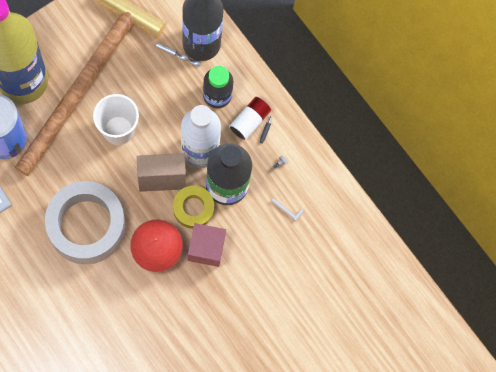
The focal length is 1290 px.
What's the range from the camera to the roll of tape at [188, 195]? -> 1.91m
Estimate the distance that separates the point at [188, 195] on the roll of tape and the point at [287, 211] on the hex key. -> 0.15m
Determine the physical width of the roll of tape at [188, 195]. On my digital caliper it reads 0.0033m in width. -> 0.0033m can't be right. It looks like about 0.06m.
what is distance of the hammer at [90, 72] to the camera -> 1.96m
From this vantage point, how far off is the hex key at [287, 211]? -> 1.92m
